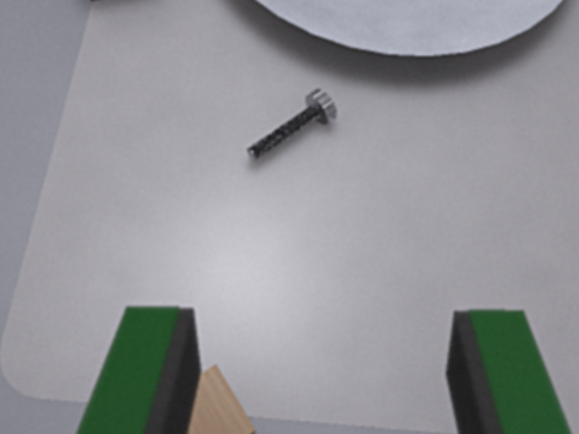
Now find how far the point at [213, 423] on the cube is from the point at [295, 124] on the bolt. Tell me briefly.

Straight line: 118 millimeters.

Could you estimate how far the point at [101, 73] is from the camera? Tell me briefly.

I'd estimate 275 millimeters.

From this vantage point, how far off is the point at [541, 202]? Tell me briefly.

The camera is 266 millimeters from the point at [541, 202].

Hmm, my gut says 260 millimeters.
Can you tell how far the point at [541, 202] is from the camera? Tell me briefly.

Close to 266 millimeters.

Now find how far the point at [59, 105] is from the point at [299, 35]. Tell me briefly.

Looks like 107 millimeters.

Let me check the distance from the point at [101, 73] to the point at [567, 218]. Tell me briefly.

Looks like 203 millimeters.

